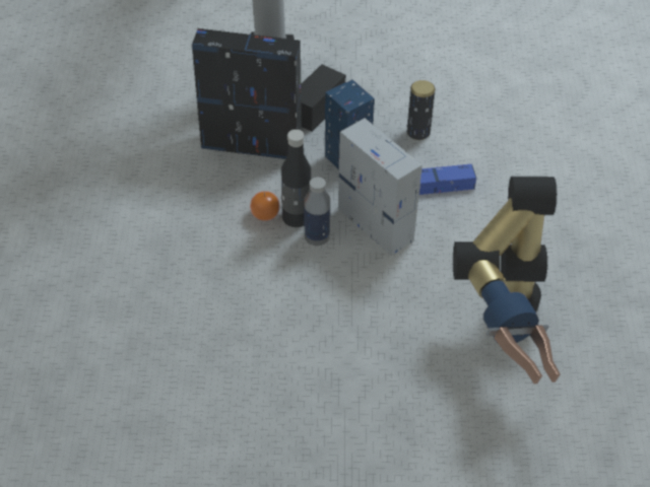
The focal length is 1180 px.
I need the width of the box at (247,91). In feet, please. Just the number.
0.7
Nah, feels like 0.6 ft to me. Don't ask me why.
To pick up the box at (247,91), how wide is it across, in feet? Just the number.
0.7
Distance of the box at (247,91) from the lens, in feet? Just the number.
7.8
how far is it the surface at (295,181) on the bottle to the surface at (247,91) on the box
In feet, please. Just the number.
0.8
